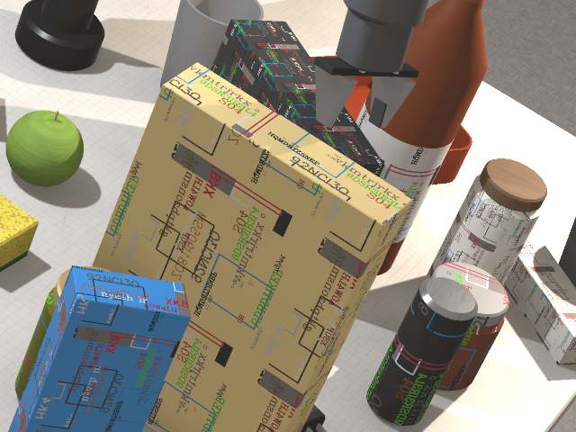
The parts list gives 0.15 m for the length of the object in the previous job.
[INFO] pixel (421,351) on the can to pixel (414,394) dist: 0.05 m
